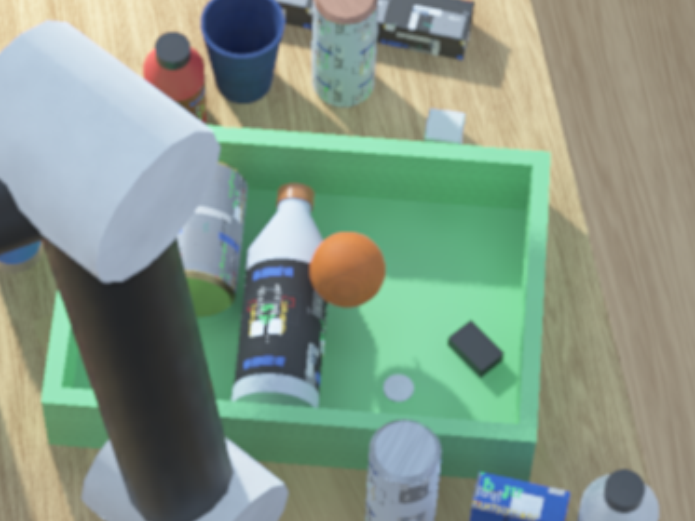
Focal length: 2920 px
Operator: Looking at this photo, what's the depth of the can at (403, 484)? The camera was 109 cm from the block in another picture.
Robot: Roughly 215 cm.
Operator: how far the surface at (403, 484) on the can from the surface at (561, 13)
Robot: It's about 155 cm.
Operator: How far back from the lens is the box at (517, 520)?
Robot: Maybe 220 cm.
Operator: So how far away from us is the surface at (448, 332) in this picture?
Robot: Approximately 236 cm.
